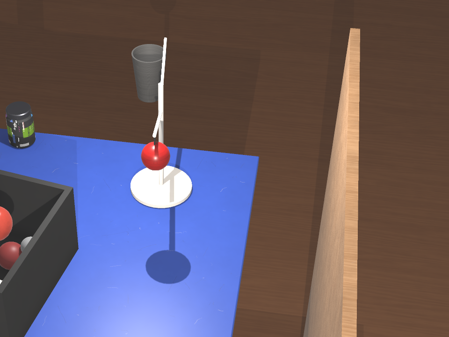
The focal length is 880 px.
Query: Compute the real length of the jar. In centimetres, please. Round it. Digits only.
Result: 11
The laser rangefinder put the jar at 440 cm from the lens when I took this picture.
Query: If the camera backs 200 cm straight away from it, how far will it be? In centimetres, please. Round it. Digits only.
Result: 640
